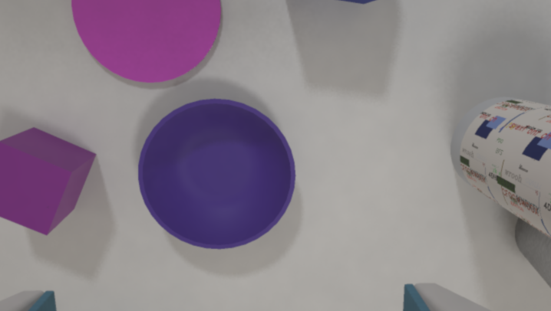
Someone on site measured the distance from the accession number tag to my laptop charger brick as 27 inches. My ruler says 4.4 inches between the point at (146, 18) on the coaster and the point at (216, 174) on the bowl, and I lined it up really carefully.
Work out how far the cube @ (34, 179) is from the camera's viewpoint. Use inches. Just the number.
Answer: 10.4
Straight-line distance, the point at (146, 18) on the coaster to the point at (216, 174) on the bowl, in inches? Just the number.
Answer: 4.4
